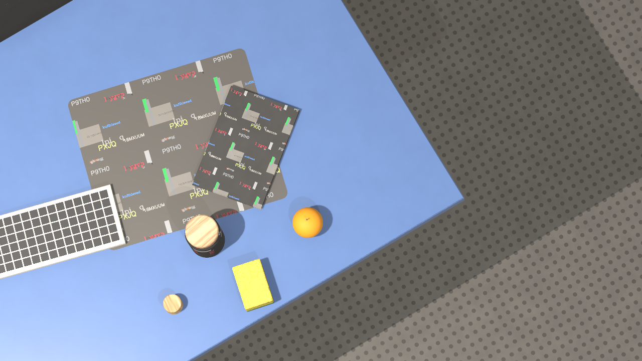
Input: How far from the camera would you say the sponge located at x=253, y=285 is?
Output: About 4.89 meters.
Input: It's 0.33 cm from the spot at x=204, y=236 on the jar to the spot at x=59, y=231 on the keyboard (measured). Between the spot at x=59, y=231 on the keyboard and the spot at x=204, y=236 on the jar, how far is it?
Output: It looks closer to 0.33 meters, so I'd double-check that 0.33 cm.
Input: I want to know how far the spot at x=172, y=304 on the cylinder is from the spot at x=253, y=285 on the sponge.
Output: About 0.17 meters.
